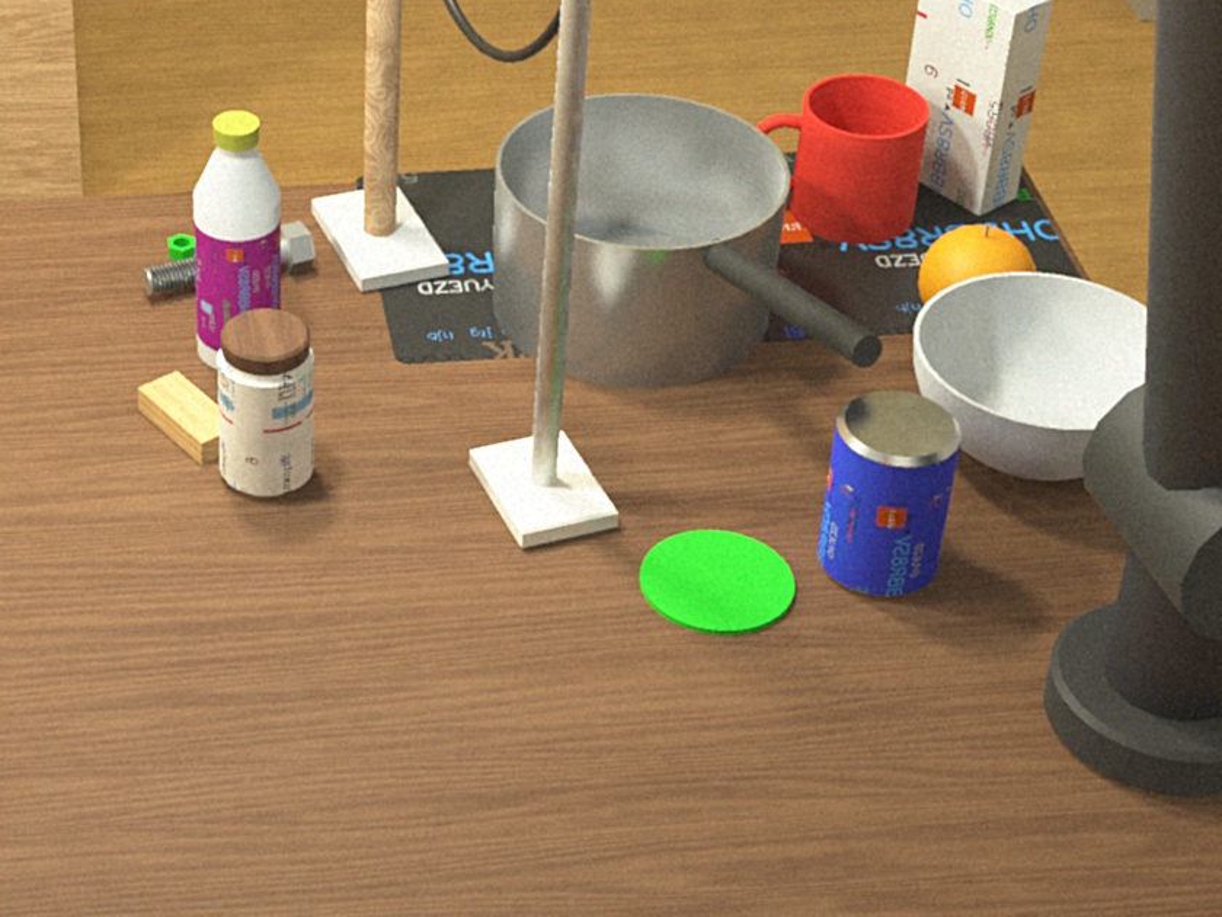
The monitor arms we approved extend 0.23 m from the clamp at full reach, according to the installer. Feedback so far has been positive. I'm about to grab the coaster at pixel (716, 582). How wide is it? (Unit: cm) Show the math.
Depth ≈ 170.6 cm
Endpoints: (640, 582), (793, 582)
Apparent size = 793 - 640 = 153 px
Focal length ≈ 2760 px
Real size = depth · apparent size / focal length = 170.6 · 153 / 2760 = 9.5 cm
